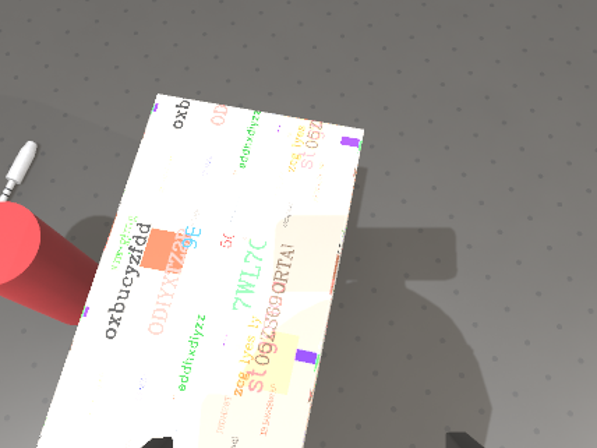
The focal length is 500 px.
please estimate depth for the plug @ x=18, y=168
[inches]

11.2 inches.

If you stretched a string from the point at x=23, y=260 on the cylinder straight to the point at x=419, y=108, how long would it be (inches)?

8.8 inches.

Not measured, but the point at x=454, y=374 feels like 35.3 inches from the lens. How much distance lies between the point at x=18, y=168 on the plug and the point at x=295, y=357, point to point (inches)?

8.4 inches.

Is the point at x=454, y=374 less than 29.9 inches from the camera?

Yes.

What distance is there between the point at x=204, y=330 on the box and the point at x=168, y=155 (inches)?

2.7 inches.

